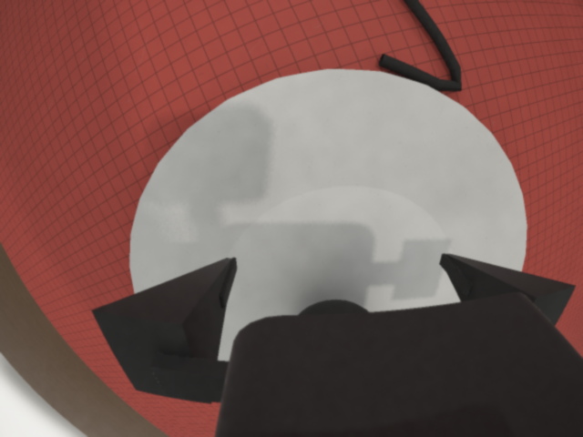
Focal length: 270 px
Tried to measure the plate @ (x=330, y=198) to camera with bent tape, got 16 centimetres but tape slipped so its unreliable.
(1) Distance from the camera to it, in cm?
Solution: 13.4 cm
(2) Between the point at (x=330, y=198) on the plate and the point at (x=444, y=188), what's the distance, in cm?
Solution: 6.1 cm
